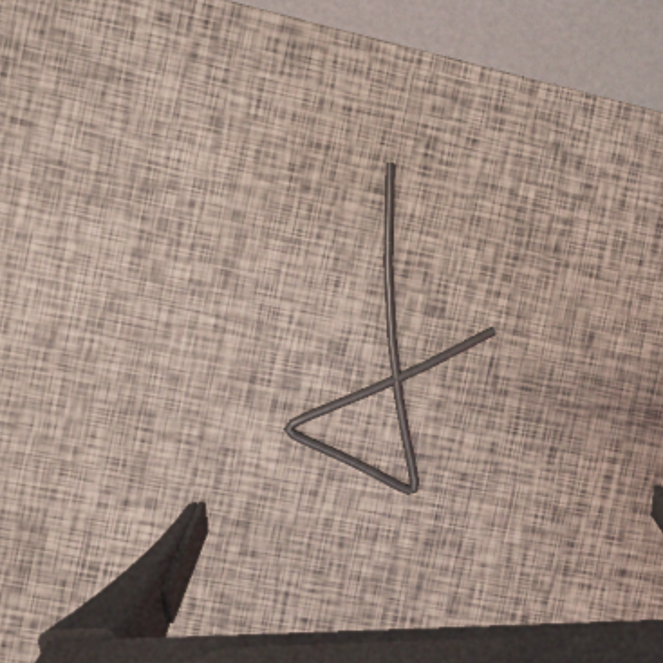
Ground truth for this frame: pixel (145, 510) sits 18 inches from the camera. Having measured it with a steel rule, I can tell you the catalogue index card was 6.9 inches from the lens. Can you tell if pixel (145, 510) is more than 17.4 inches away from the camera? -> yep
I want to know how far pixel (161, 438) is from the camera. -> 17.9 inches
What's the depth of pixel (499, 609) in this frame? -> 18.4 inches
